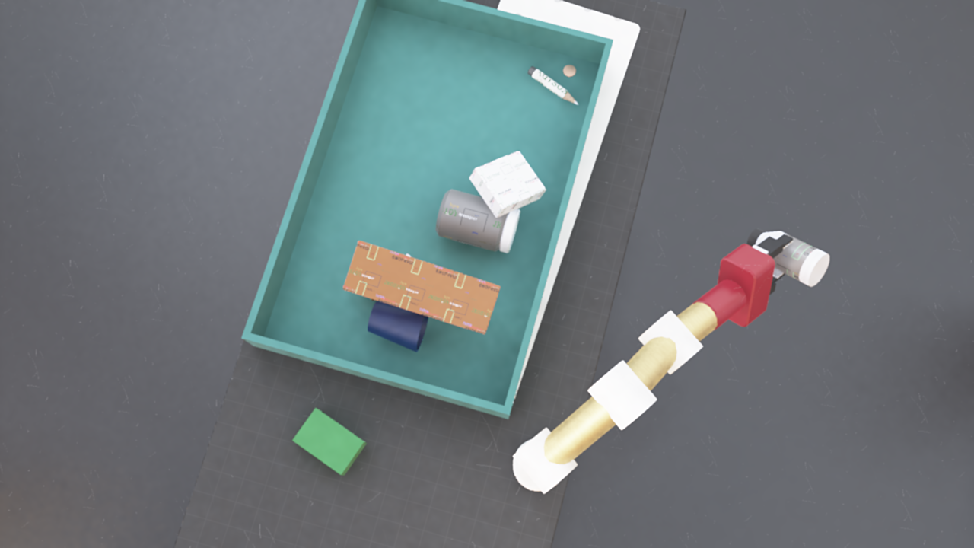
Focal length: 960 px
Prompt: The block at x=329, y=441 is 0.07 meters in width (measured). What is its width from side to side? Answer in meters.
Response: 0.07 meters

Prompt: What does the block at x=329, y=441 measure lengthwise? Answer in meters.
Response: 0.11 meters

